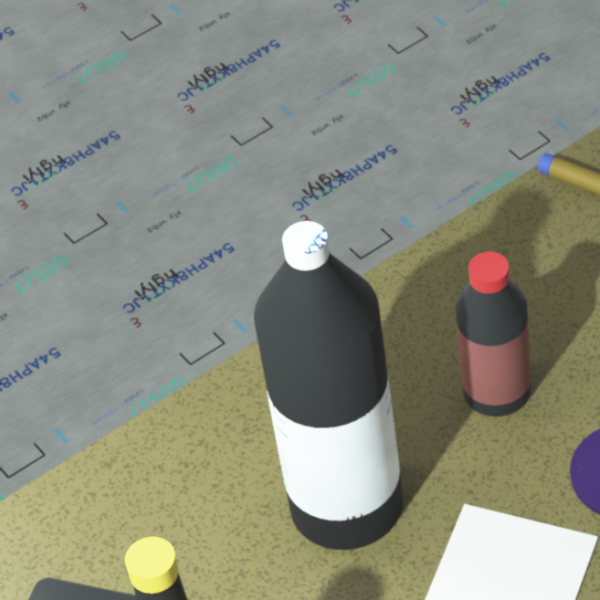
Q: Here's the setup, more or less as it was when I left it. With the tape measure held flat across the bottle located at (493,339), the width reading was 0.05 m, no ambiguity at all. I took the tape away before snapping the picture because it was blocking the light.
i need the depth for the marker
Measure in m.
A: 1.93
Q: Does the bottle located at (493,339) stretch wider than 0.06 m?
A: No.
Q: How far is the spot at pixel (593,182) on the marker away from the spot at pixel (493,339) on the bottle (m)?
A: 0.24
